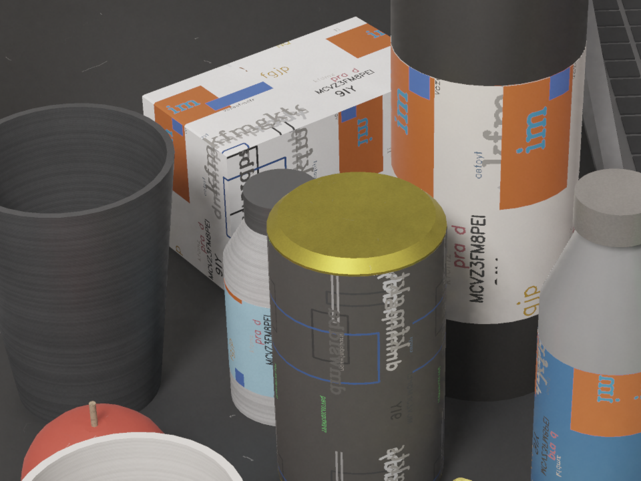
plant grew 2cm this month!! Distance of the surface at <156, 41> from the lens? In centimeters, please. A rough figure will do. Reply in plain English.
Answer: The depth of the surface at <156, 41> is 110cm.
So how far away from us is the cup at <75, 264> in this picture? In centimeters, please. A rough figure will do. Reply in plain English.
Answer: The z-distance from the camera to the cup at <75, 264> is 76cm.
